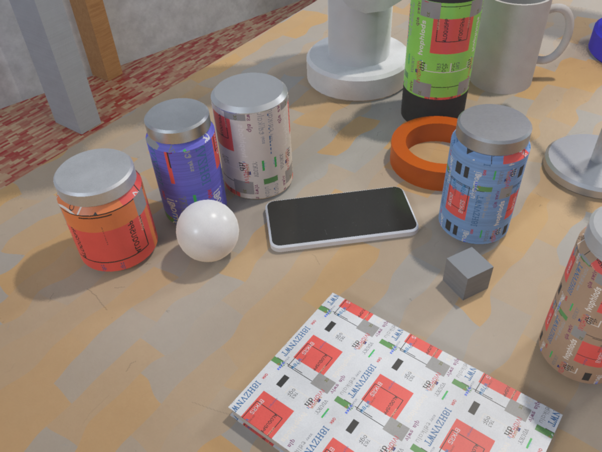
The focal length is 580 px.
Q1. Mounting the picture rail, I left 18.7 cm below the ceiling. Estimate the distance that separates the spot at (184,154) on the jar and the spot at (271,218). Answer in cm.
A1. 10.9 centimeters.

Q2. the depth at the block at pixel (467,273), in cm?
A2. 47.6 centimeters.

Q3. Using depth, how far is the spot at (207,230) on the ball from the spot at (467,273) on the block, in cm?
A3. 22.3 centimeters.

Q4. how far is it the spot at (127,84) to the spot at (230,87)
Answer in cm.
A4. 231.6 centimeters.

